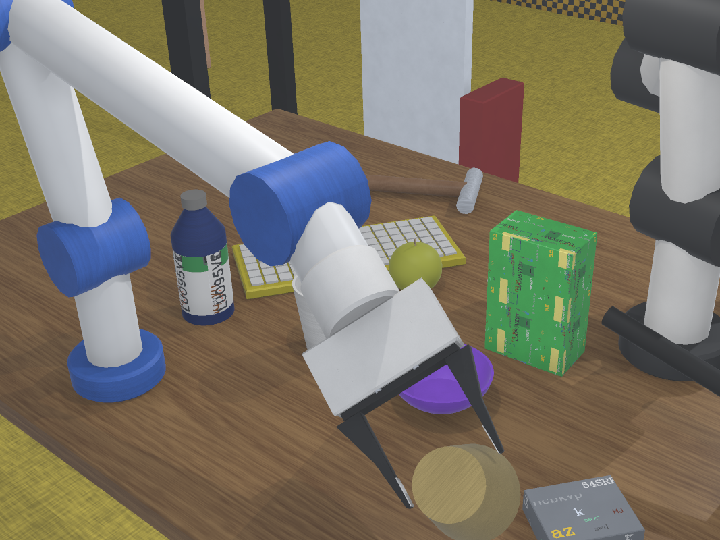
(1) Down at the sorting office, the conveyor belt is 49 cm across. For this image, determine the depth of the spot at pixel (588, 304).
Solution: 108.4 cm
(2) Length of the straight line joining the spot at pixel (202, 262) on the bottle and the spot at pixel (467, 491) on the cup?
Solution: 58.5 cm
